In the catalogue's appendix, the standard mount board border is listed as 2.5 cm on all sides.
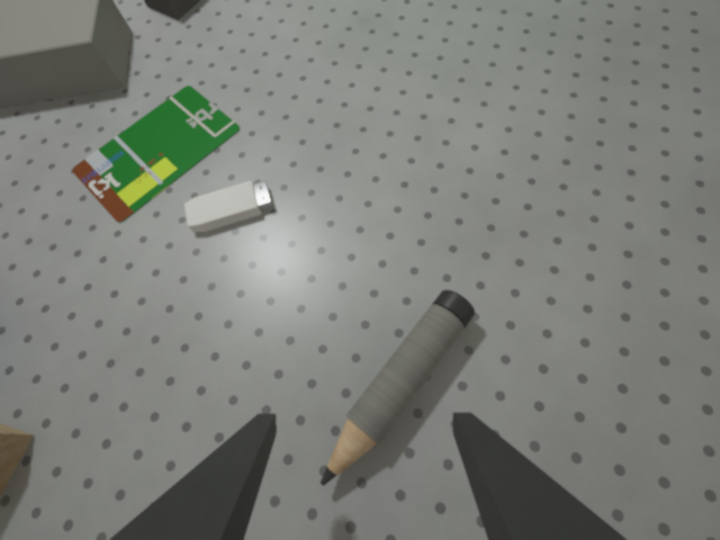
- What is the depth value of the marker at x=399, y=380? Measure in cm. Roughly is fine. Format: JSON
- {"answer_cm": 16}
